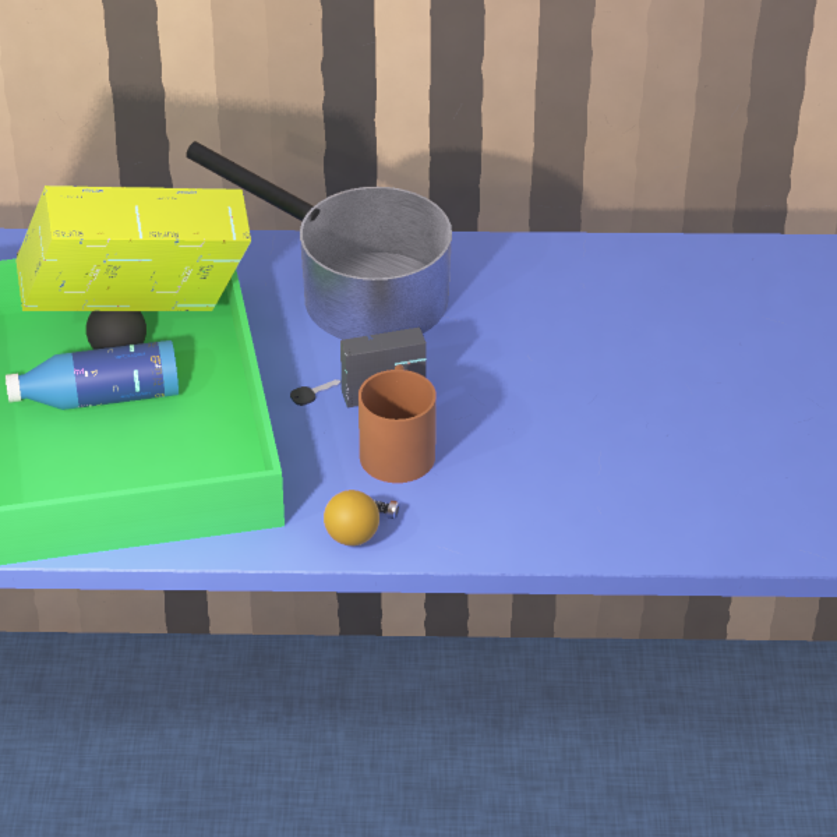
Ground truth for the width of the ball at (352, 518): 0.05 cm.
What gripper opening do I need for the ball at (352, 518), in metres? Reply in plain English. Roughly 0.05 m. The 0.05 cm figure must have the wrong number or unit.
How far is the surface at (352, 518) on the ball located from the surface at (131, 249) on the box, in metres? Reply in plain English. ~0.37 m
